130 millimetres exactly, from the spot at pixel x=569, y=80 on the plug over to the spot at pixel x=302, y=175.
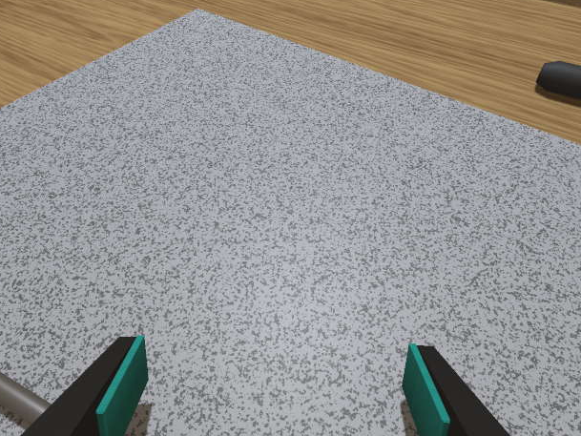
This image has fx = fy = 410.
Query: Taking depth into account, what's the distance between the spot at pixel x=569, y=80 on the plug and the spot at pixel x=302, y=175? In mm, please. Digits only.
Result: 130
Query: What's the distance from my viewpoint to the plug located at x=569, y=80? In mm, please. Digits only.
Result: 183
